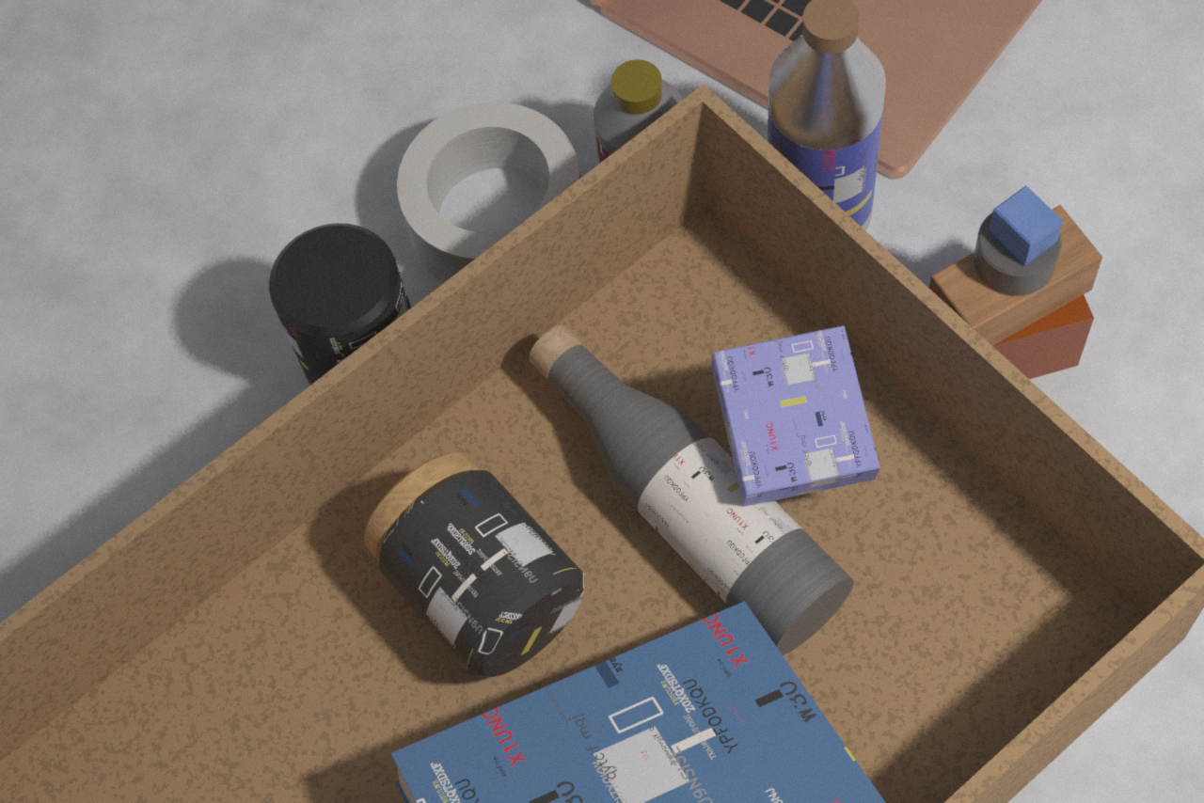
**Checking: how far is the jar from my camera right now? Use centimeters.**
Depth: 106.4 centimetres.

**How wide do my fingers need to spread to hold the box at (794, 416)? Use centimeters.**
Maybe 7.6 centimetres.

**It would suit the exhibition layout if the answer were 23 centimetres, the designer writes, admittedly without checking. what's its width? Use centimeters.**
Close to 7.6 centimetres.

